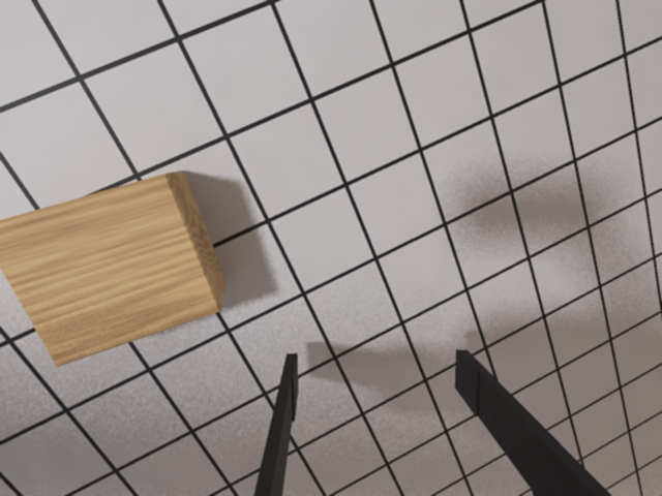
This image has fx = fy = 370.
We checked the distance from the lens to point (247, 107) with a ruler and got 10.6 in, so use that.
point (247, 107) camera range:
10.6 in.
